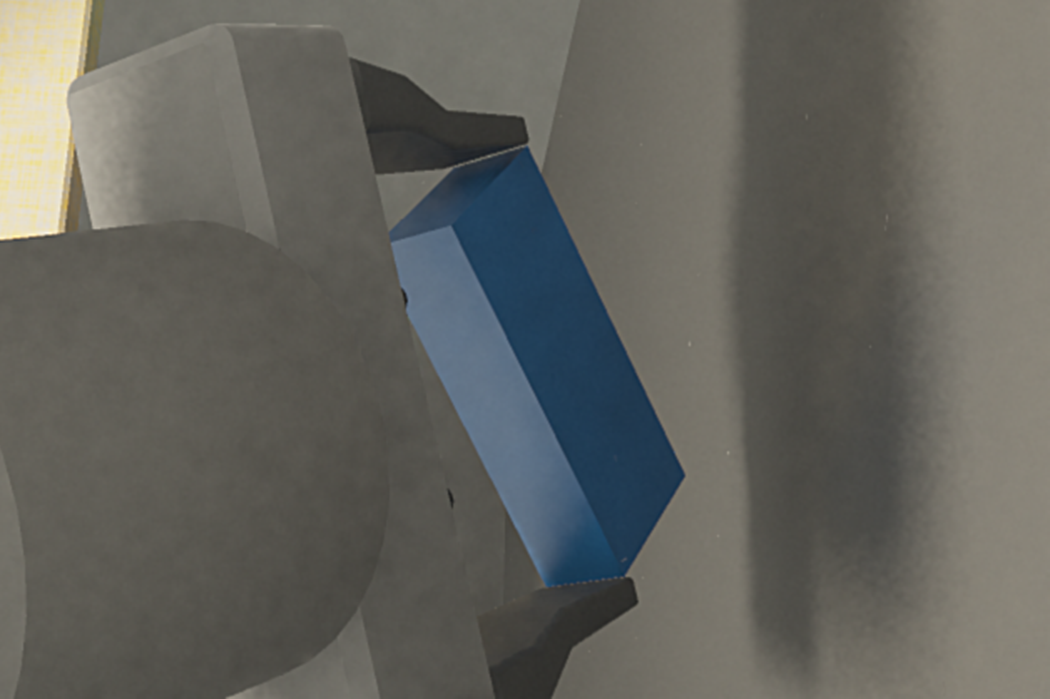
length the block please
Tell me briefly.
83 mm.
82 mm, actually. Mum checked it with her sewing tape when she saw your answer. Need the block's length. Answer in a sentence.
The answer is 82 mm.
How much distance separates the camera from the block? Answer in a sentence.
It's 351 mm away.
